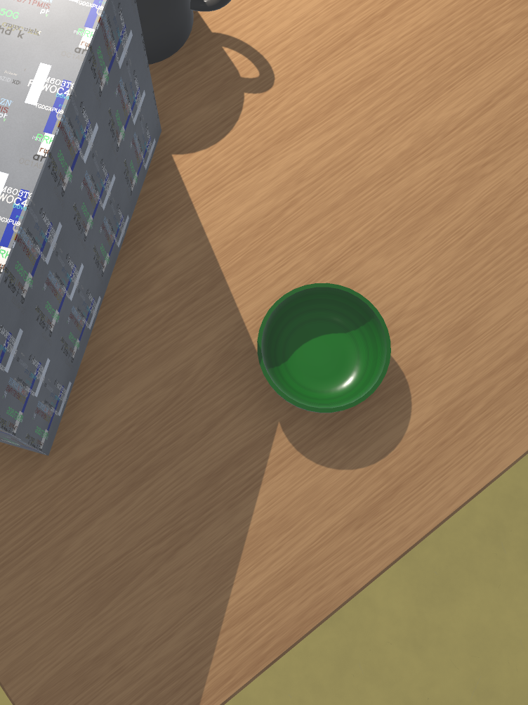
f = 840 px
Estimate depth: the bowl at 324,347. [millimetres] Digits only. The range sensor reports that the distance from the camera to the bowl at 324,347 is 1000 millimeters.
1000

